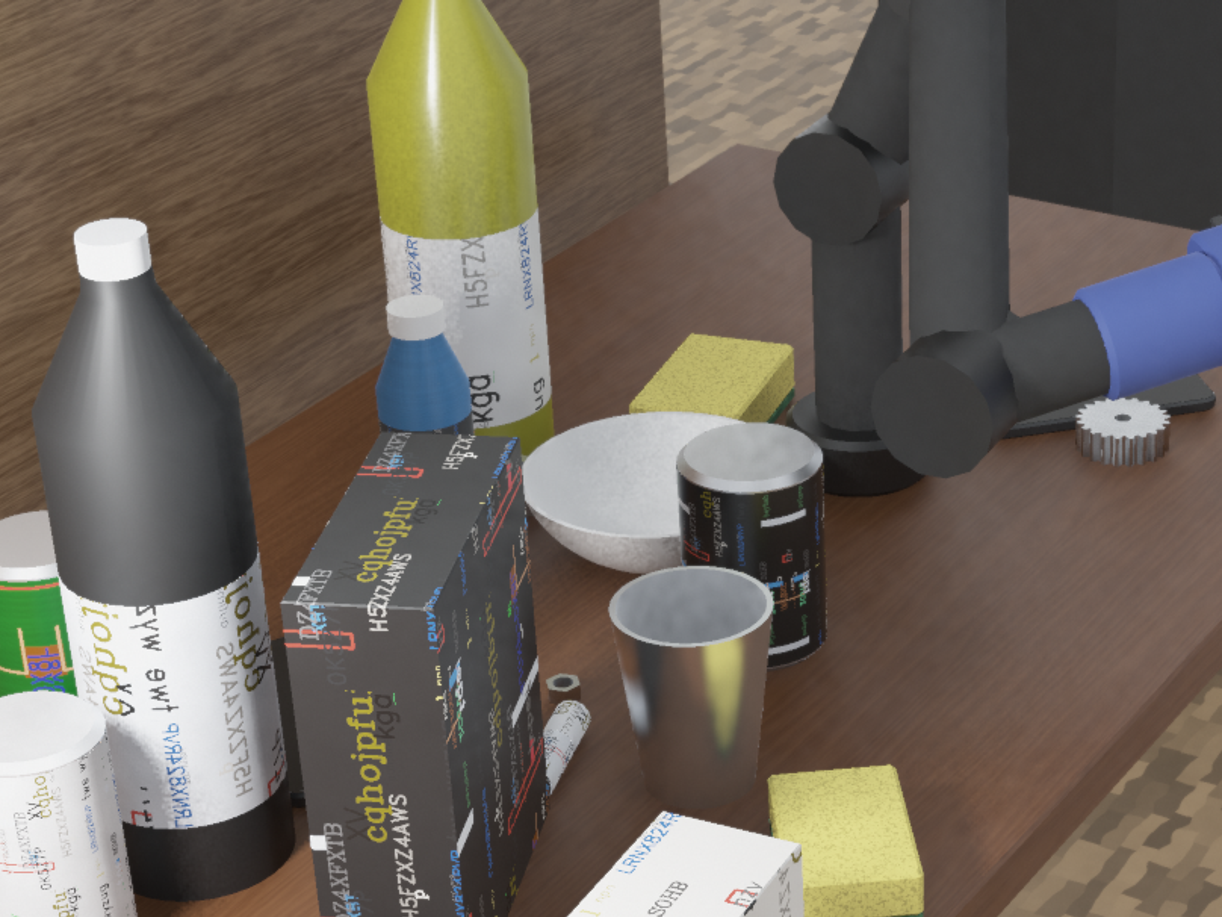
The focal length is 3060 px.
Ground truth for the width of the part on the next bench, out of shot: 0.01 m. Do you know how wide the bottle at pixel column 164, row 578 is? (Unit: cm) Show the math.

Depth ~ 133.8 cm
Endpoints: (59, 575), (256, 542)
Apparent span = sqrt((256 - 59)**2 + (575 - 542)**2) = 200 px
Real span = depth * apparent span / focal length = 133.8 * 200 / 3060 = 8.7 cm
